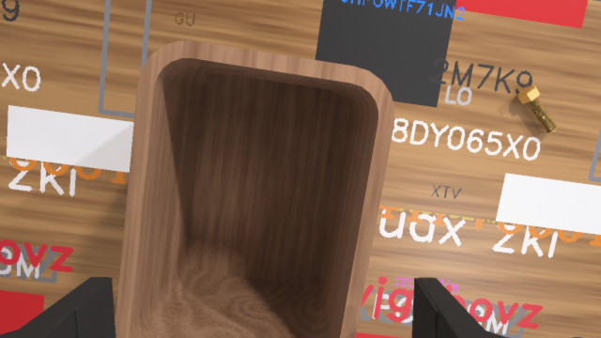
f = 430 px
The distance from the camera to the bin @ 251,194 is 0.2 m.
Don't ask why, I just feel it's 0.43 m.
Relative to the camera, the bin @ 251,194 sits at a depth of 0.2 m.
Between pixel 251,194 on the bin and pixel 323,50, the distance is 0.07 m.
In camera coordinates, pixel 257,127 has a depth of 0.19 m.
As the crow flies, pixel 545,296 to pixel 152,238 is 0.19 m.
